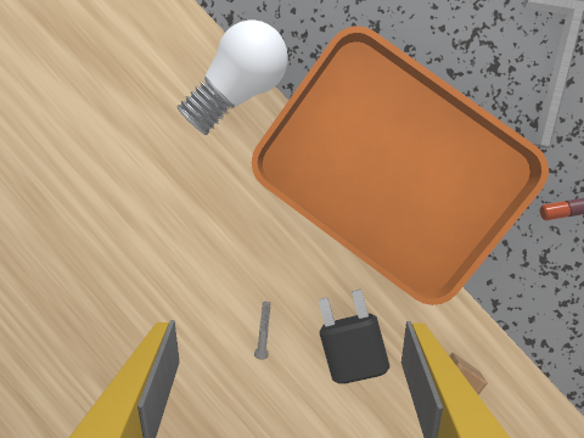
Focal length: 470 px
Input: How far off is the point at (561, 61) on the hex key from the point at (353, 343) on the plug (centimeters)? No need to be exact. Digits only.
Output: 21
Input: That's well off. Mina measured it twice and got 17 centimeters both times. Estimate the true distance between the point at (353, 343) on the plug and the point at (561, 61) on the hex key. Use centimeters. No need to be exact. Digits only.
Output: 17
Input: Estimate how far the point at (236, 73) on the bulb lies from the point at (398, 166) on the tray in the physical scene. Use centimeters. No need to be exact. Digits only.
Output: 9
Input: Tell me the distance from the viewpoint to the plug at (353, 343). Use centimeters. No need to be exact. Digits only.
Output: 24
